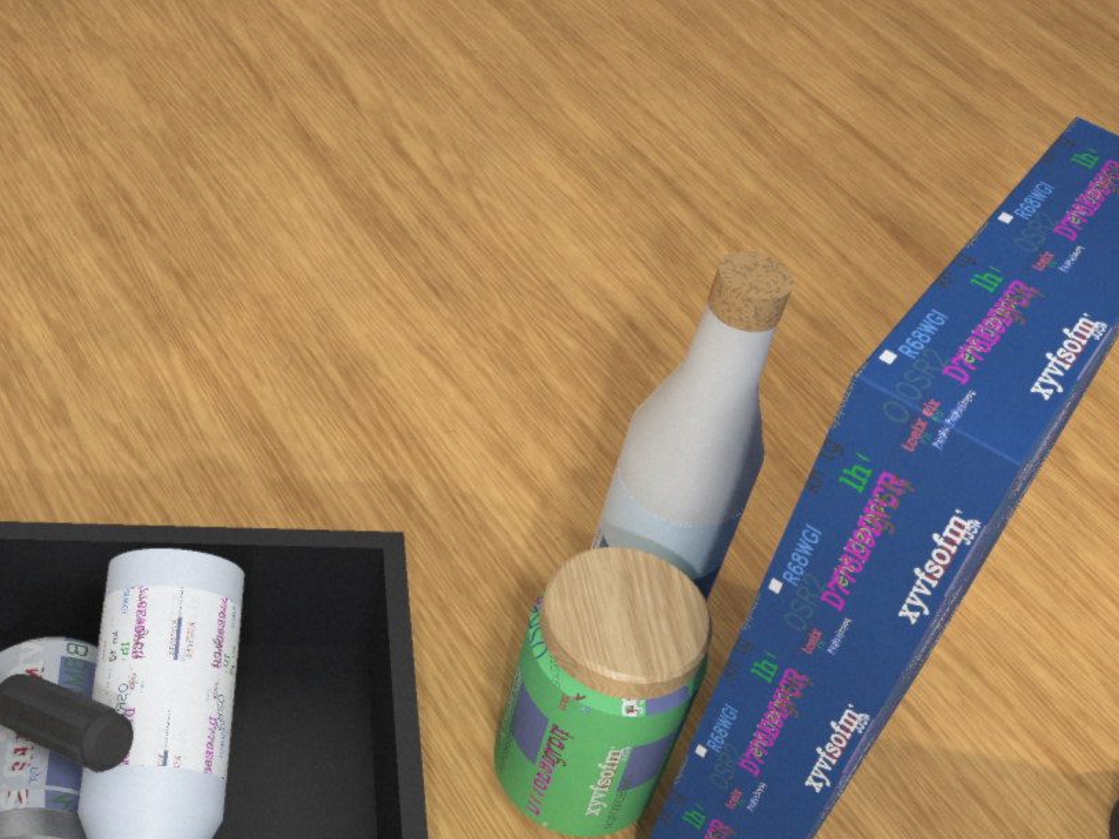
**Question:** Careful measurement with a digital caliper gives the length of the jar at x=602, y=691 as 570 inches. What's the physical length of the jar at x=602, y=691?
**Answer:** About 5.1 inches, going by the photo. Is 570 inches a typo?

